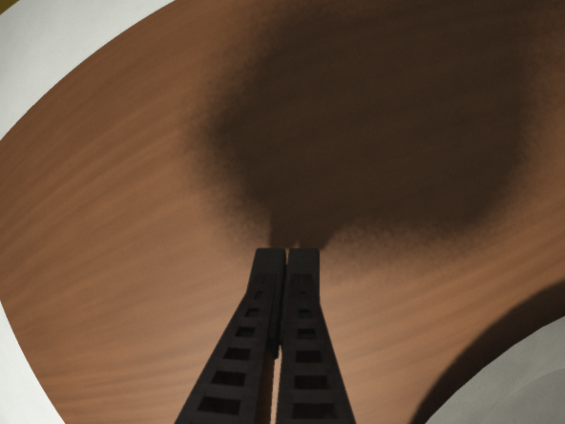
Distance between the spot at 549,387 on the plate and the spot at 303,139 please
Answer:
That's roughly 0.17 m.
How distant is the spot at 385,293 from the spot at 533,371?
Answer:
I get 0.08 m.
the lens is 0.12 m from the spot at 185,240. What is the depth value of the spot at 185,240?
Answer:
It's 0.12 m.
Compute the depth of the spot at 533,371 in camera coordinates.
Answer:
The depth is 0.09 m.
